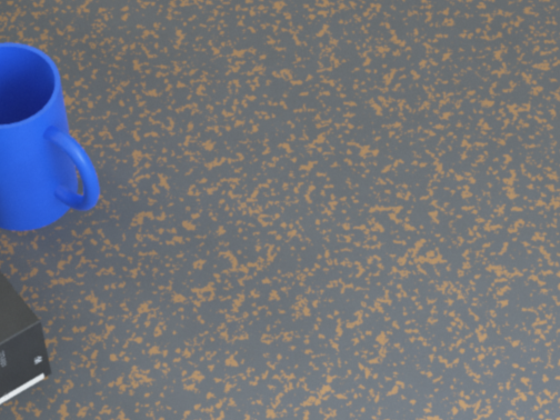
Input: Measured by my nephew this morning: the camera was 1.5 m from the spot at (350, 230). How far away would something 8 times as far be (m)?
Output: 12
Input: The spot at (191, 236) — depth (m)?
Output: 1.5
